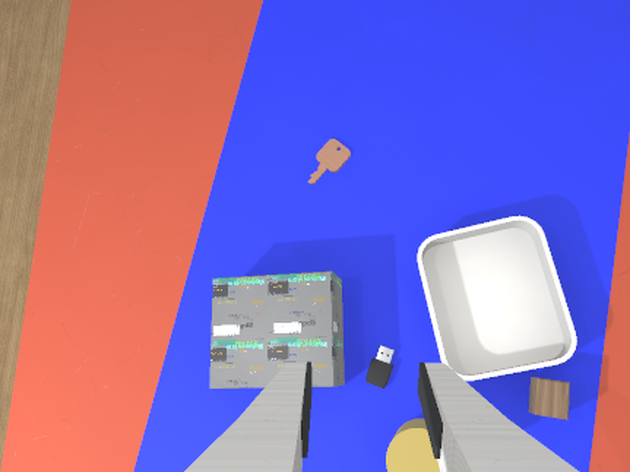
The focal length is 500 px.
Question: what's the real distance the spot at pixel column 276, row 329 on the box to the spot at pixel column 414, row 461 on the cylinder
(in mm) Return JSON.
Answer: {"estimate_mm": 143}

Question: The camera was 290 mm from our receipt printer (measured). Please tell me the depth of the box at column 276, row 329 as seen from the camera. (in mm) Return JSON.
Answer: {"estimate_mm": 401}

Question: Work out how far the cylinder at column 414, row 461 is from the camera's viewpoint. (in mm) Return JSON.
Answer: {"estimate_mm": 337}

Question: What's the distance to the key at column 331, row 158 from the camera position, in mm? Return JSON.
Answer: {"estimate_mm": 475}

